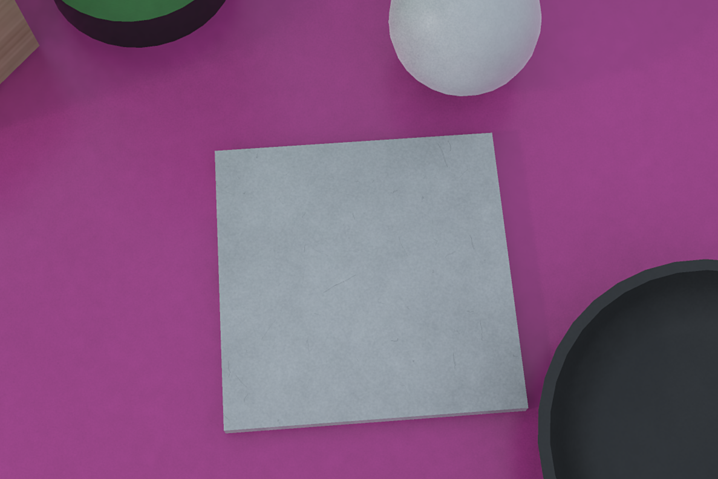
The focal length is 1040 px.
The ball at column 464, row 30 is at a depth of 27.3cm.
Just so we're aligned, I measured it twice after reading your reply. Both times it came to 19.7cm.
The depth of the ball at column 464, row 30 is 19.7cm.
